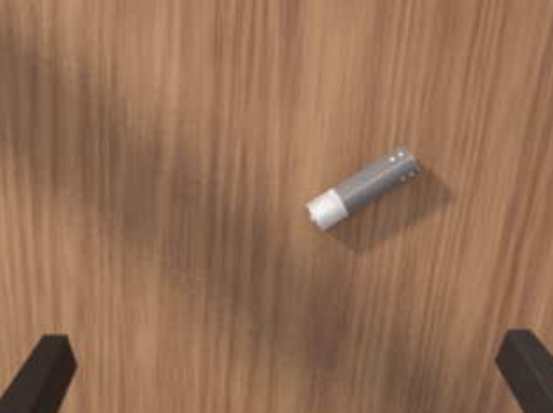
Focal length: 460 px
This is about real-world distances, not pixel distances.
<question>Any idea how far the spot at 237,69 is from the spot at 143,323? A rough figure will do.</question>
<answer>13 cm or so.</answer>
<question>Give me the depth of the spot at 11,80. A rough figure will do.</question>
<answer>21 cm from the camera.</answer>
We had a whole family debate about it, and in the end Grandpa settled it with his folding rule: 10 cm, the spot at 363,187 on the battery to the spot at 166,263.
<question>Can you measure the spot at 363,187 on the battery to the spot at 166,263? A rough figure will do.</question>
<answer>It's 10 cm.</answer>
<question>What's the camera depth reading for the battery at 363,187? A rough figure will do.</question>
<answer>That's 21 cm.</answer>
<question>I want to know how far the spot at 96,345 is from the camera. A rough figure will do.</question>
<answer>23 cm from the camera.</answer>
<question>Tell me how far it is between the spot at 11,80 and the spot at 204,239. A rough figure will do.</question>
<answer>I get 11 cm.</answer>
